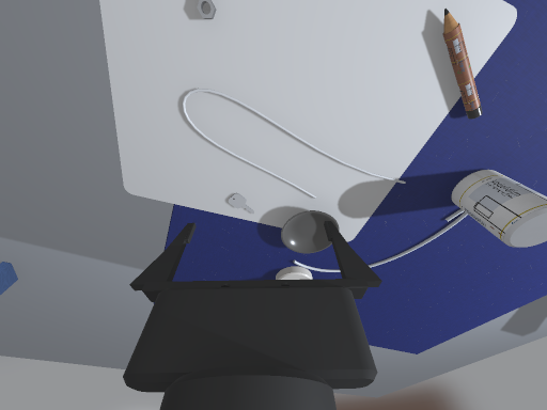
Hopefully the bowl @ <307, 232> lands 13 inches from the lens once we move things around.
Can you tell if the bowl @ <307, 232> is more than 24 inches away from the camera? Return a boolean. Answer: false
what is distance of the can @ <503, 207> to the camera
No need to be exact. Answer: 11 inches
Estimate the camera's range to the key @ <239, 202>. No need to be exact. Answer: 14 inches
